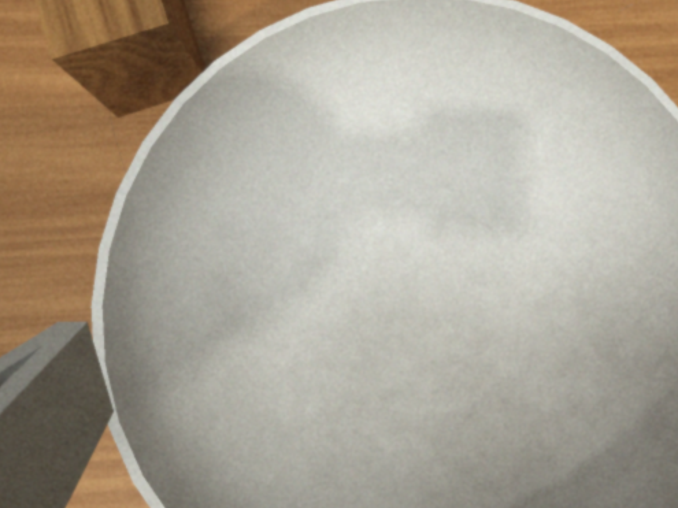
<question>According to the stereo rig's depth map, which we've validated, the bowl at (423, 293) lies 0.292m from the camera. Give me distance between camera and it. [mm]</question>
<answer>292 millimetres</answer>
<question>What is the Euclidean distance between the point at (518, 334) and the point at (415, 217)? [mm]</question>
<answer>roughly 67 millimetres</answer>
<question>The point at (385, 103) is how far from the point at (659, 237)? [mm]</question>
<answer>roughly 125 millimetres</answer>
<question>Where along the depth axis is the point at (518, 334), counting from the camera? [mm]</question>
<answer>roughly 285 millimetres</answer>
